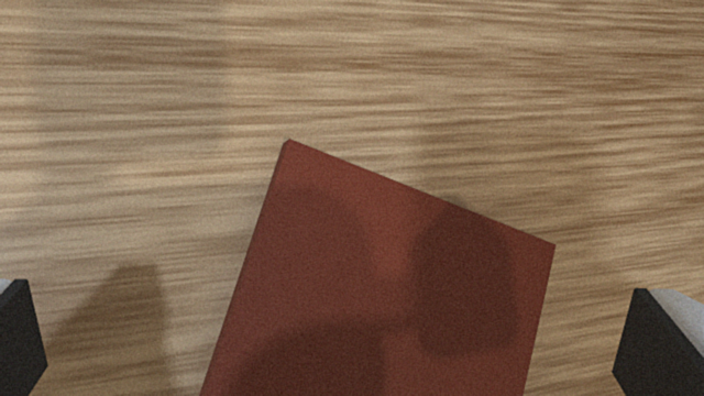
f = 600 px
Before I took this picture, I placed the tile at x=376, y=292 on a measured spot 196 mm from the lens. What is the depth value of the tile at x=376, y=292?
196 mm

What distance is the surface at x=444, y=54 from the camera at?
about 224 mm

